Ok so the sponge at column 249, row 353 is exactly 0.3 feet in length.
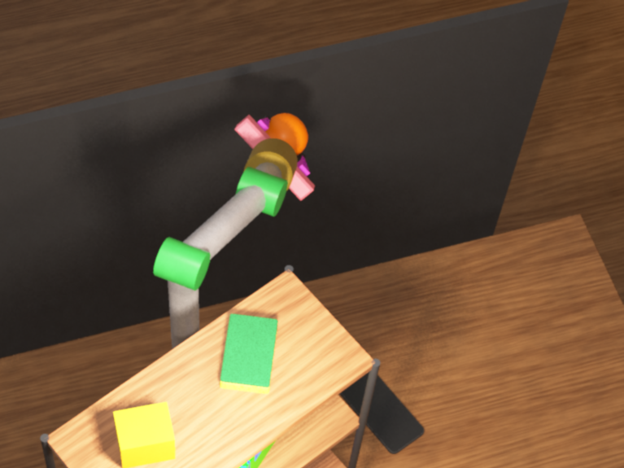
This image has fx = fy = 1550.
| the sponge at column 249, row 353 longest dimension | 0.3 feet. |
